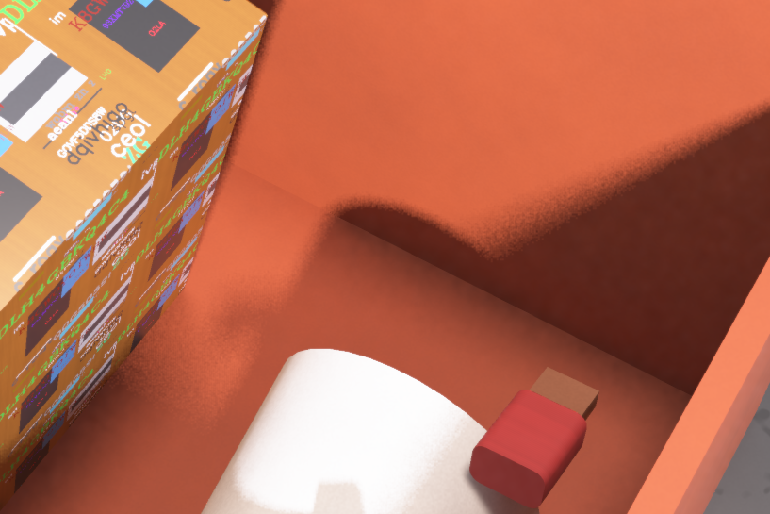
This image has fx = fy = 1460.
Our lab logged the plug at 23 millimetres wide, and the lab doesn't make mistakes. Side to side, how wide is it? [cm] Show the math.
Physical size ~ 2.3 cm (given)
There's nothing to calculate: the width is 2.3 cm.
